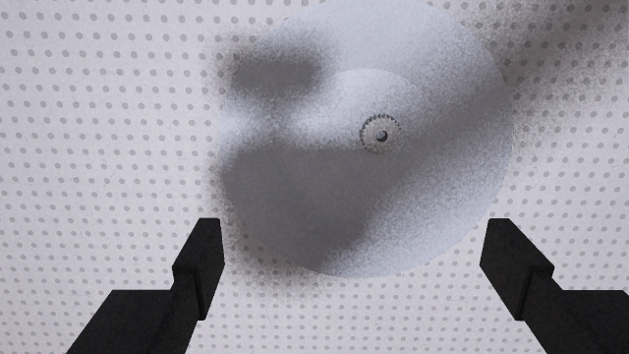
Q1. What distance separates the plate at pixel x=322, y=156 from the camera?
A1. About 225 mm from the camera.

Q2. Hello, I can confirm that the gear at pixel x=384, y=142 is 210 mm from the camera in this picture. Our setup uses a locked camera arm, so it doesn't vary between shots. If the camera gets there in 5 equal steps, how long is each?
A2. It works out to 42 mm.

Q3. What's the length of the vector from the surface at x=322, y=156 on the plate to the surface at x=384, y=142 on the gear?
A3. 36 mm

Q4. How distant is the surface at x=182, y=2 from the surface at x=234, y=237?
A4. It comes to 138 mm.

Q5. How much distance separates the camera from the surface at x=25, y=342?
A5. Depth: 275 mm.

